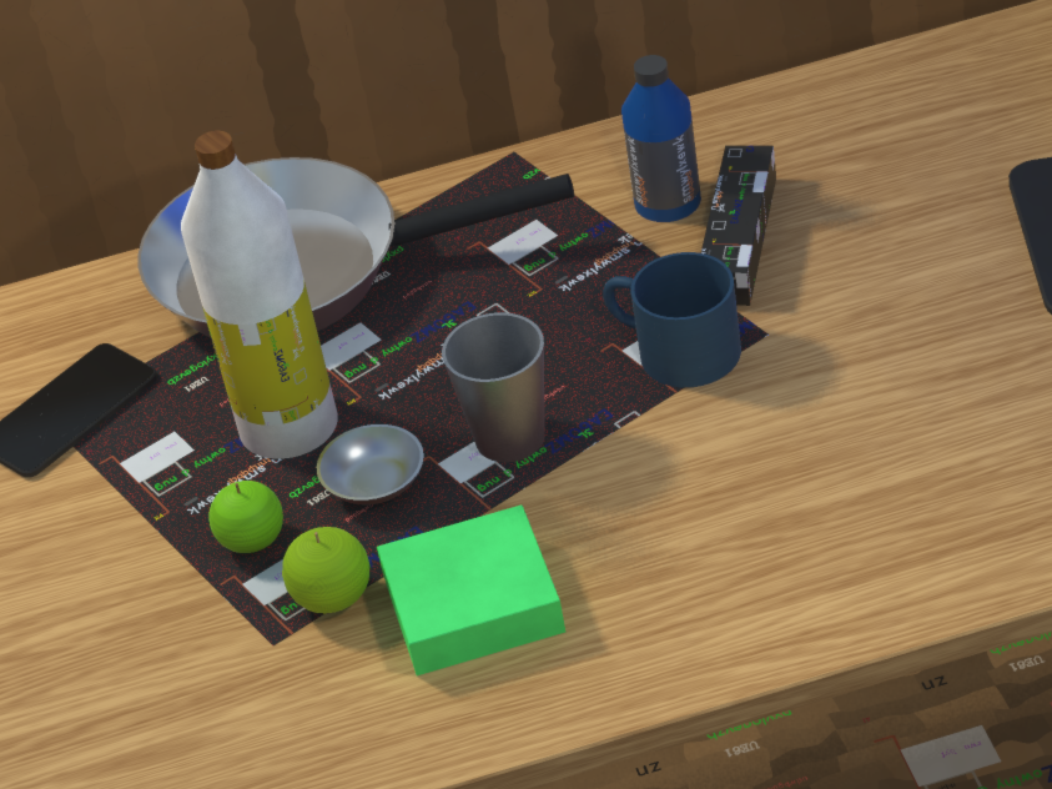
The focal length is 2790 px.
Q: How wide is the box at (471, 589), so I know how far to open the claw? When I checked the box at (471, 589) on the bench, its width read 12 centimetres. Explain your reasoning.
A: True size ≈ 12.0 cm (from the question)
Answer: 12.0 cm
